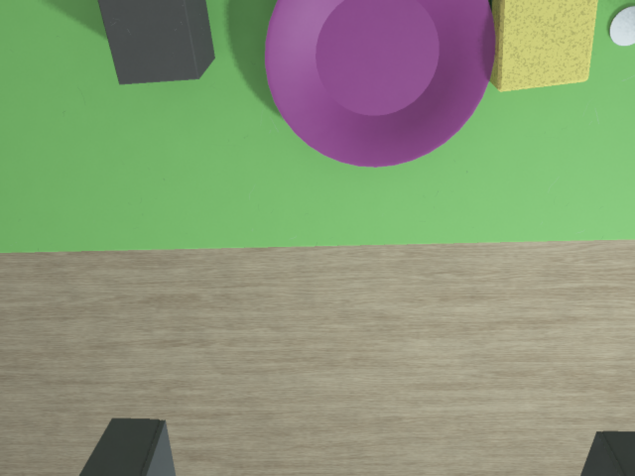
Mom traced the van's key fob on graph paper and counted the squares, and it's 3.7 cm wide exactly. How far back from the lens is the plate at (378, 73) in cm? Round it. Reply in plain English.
I'd say 38 cm.

